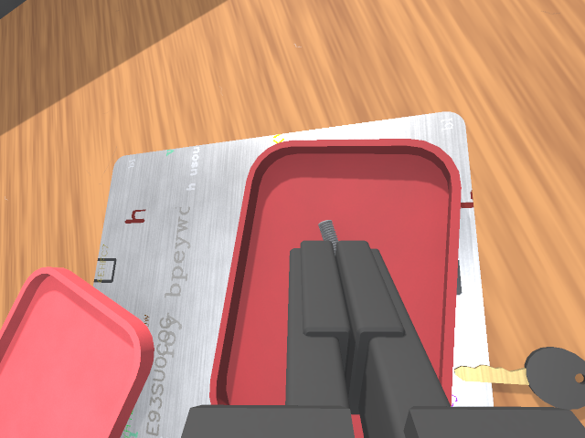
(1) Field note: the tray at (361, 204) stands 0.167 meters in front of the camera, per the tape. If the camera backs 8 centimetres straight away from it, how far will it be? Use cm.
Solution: 24.7 centimetres
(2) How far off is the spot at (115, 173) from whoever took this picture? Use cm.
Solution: 23.7 centimetres
